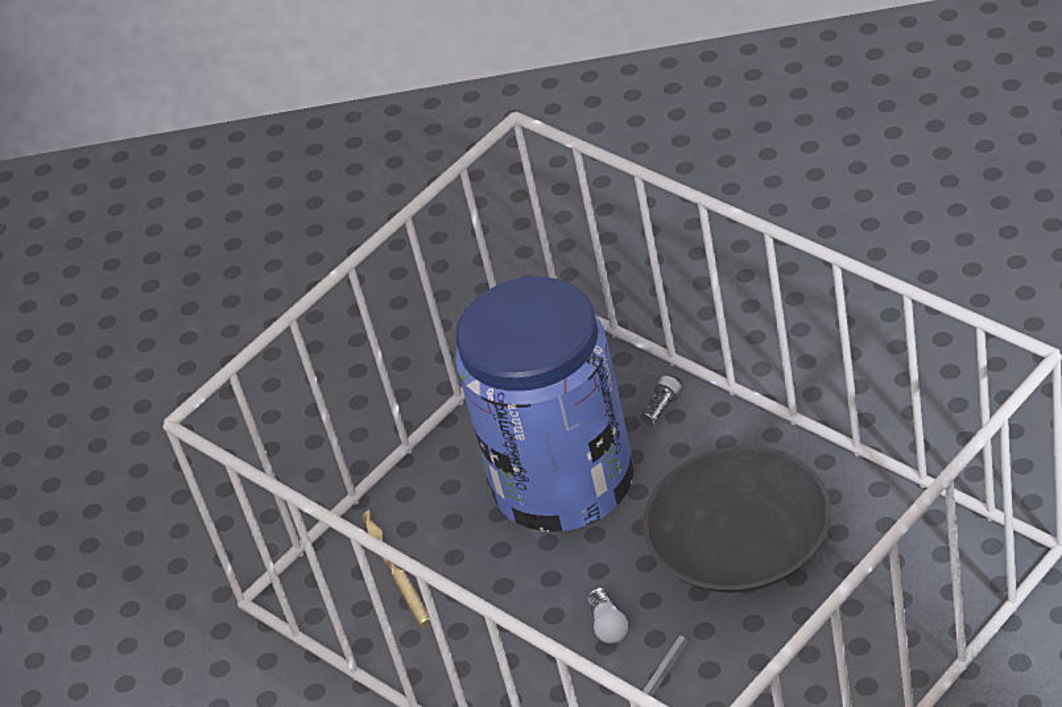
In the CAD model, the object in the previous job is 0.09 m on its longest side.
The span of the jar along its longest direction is 0.15 m.
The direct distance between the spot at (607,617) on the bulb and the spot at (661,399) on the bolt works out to 0.17 m.
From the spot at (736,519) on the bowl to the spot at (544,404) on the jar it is 0.14 m.
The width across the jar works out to 0.08 m.
